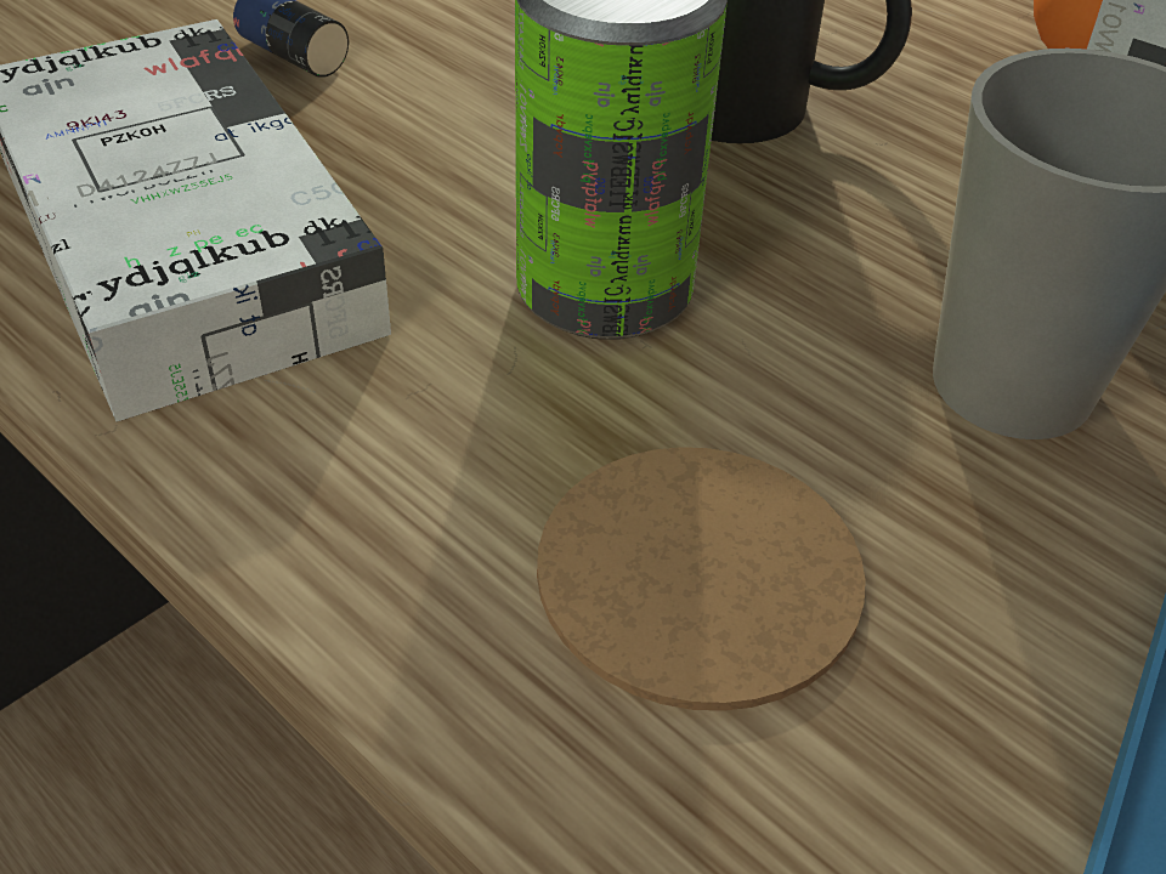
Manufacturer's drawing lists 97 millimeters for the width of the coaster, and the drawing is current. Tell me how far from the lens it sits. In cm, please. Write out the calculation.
Actual size ≈ 9.7 cm, as given
Endpoints: (537, 571), (864, 586)
Apparent size = sqrt((864 - 537)^2 + (586 - 571)^2) = 327 px
Focal length ≈ 1310 px
Distance = focal length * actual size / apparent size = 1310 * 9.7 / 327 = 38.9 cm
